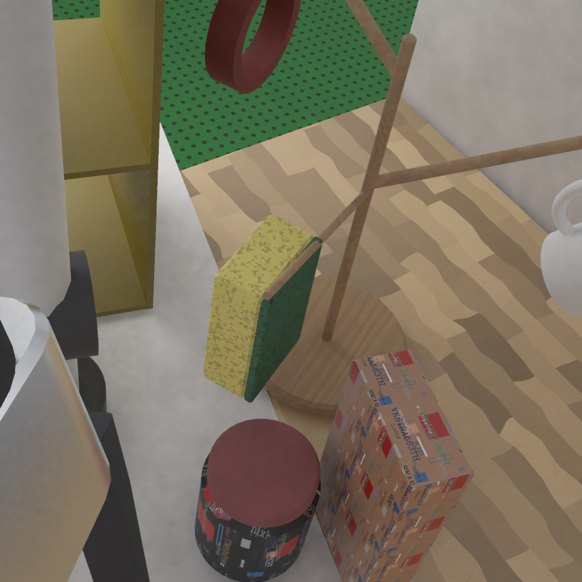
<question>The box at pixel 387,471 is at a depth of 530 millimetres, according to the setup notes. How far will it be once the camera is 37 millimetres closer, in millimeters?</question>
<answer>493 millimetres</answer>
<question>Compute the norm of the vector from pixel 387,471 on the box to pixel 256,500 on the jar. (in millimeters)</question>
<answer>Approximately 90 millimetres</answer>
